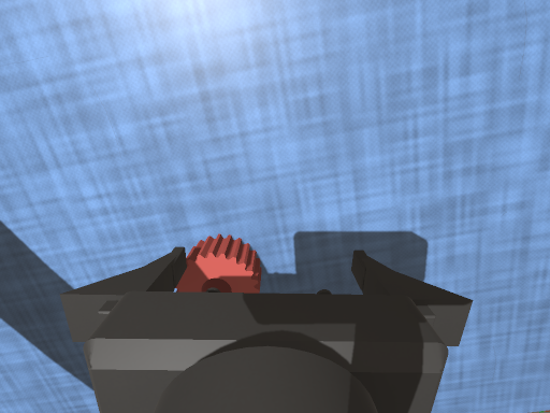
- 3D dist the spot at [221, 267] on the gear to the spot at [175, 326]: 7 centimetres
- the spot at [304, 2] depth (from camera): 11.7 centimetres
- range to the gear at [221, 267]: 13.5 centimetres
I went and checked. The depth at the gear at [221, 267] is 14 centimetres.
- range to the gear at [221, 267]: 14 centimetres
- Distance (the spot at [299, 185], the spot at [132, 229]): 9.9 centimetres
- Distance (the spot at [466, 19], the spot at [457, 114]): 4.1 centimetres
